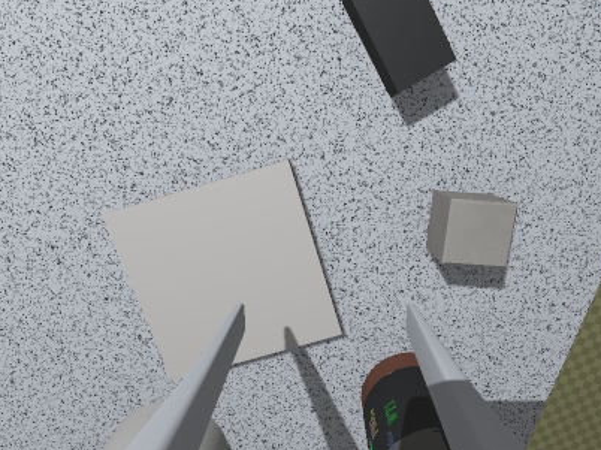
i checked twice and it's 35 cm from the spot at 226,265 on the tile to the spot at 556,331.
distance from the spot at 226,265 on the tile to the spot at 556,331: 35 cm
